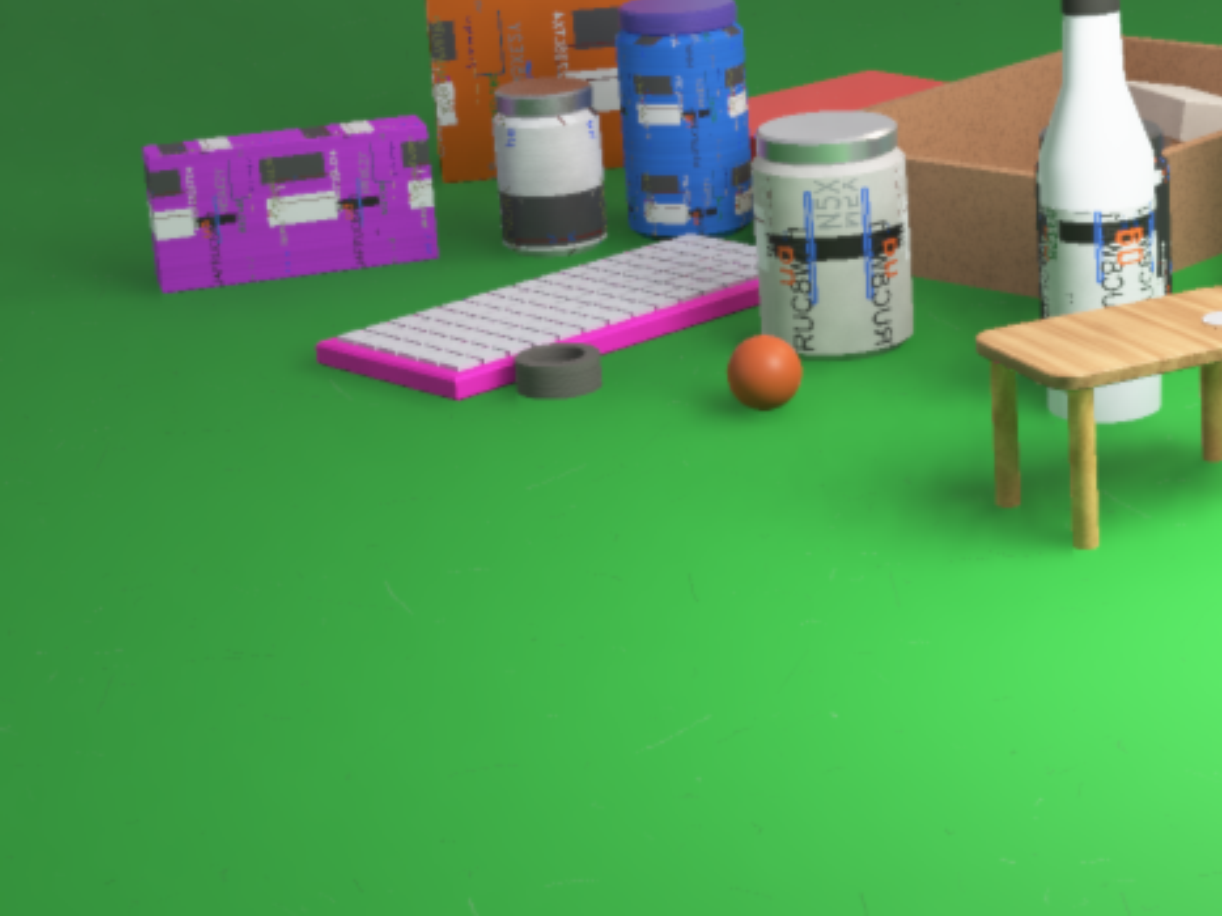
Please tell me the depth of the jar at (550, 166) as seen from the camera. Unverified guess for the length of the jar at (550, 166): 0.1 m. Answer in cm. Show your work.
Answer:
True size ≈ 11.4 cm
Endpoints: (542, 80), (556, 255)
Size in pixels = sqrt((556 - 542)^2 + (255 - 80)^2) = 176 px
Focal length ≈ 3220 px
Depth = focal length * true size / size in pixels = 3220 * 11.4 / 176 = 208.6 cm
